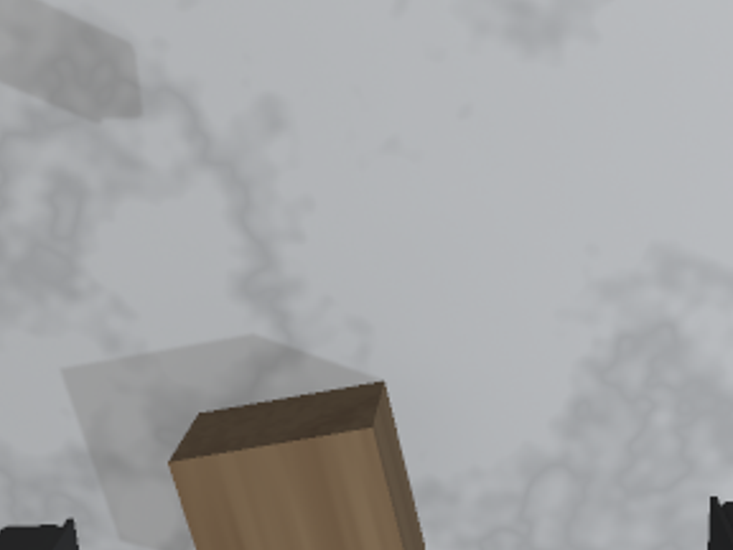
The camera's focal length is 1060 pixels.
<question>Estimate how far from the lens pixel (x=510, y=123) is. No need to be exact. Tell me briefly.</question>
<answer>Estimated at 18 cm.</answer>
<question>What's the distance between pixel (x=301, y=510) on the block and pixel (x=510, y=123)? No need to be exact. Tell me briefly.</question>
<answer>Just about 8 cm.</answer>
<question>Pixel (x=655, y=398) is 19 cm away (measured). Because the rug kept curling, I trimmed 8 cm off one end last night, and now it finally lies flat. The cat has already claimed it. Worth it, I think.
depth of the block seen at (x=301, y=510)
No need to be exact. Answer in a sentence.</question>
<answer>That's 18 cm.</answer>
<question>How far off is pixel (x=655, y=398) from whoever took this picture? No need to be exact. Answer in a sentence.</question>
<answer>The stated value is 19 cm.</answer>
